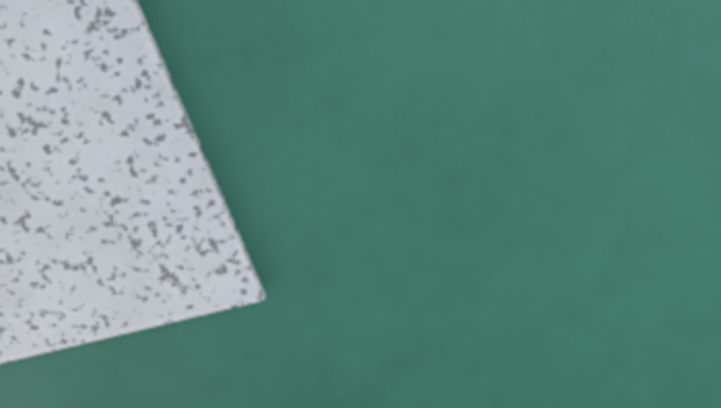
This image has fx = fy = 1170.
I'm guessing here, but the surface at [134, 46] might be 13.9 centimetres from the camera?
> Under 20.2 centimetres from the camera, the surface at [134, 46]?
No
